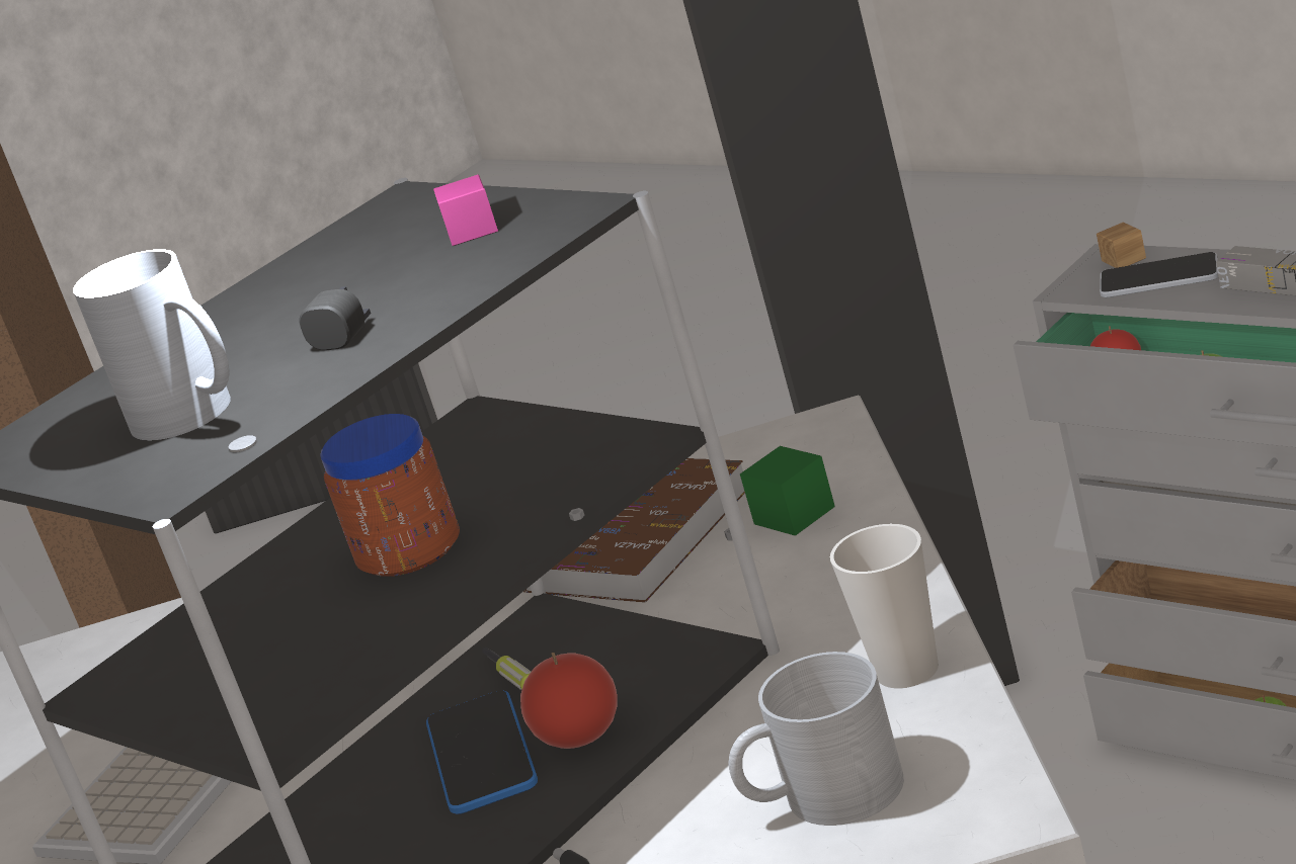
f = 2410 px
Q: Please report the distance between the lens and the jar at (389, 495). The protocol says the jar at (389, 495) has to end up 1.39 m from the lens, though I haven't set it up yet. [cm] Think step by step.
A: Physical size ≈ 8.2 cm
Opposite edges: (337, 513), (441, 477)
Size in the image = √((441 − 337)² + (513 − 477)²) = 110 px
Depth = focal length × physical size / size in the image = 2410 × 8.2 / 110 = 179.7 cm
